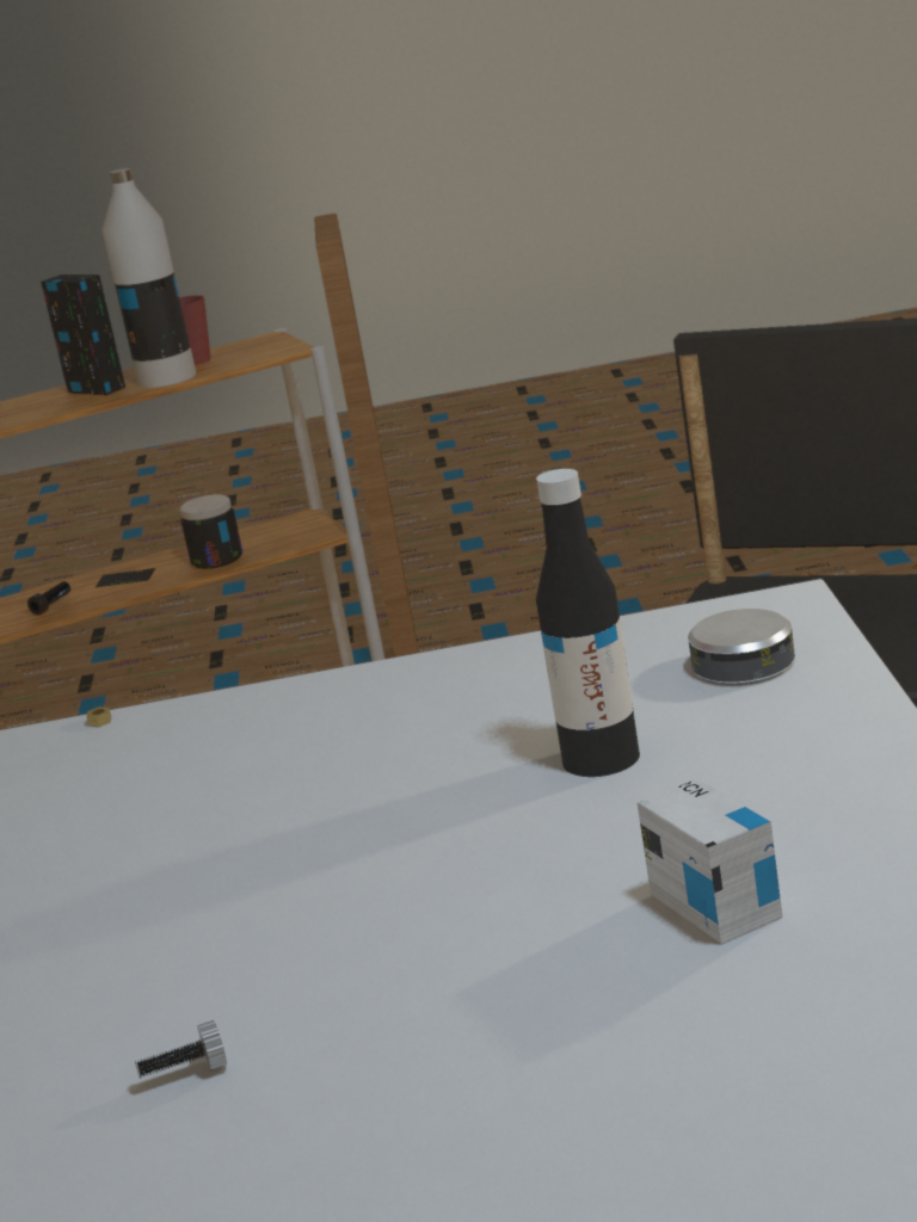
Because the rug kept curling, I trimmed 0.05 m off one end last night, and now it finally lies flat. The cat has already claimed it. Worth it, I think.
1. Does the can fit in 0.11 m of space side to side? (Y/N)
Y
